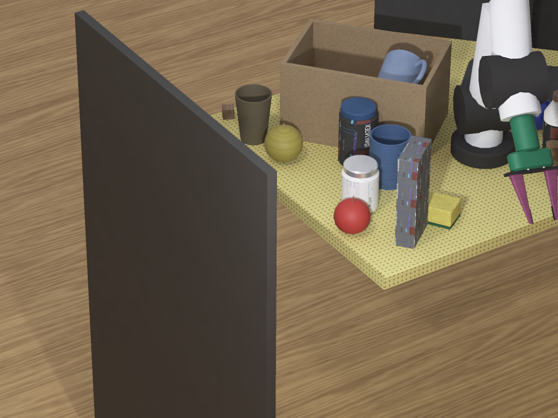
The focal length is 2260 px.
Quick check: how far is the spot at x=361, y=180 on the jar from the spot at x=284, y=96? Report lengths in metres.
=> around 0.32 m
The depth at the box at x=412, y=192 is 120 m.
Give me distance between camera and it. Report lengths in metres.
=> It looks closer to 4.16 m, so I'd double-check that 120 m.
